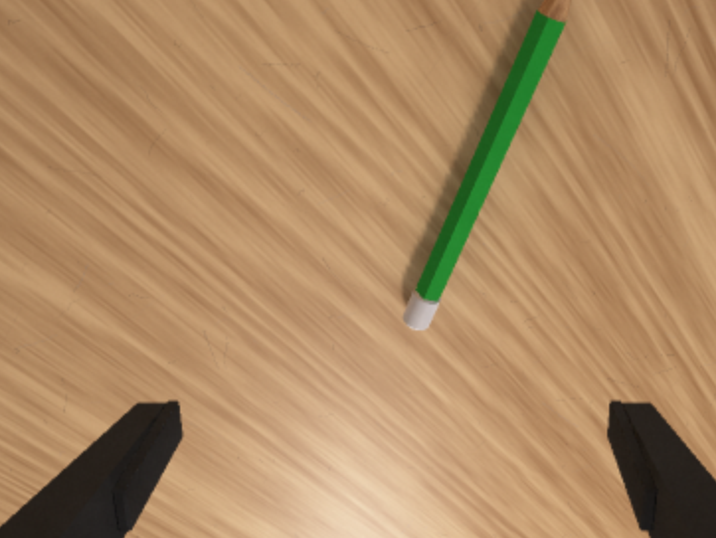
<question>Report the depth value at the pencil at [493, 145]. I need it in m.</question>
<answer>0.2</answer>
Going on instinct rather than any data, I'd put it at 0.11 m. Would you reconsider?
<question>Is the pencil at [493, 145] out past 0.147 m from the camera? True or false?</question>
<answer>True.</answer>
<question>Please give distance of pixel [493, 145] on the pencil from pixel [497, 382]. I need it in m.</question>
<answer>0.104</answer>
